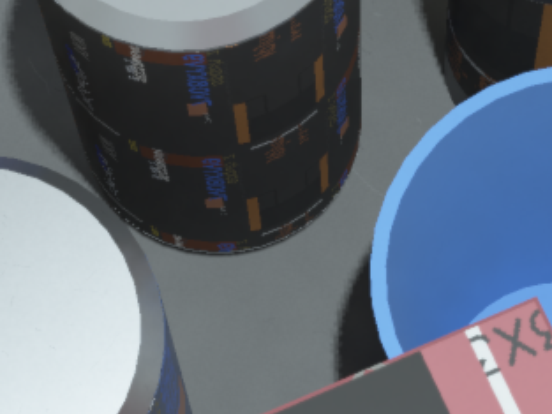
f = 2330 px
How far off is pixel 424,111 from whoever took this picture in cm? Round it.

The camera depth at pixel 424,111 is 56 cm.

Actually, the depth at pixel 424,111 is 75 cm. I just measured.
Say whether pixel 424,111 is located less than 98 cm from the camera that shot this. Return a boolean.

true

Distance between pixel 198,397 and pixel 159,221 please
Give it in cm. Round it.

As the crow flies, pixel 198,397 to pixel 159,221 is 6 cm.

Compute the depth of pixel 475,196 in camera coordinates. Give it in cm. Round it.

The distance from the camera to pixel 475,196 is 66 cm.

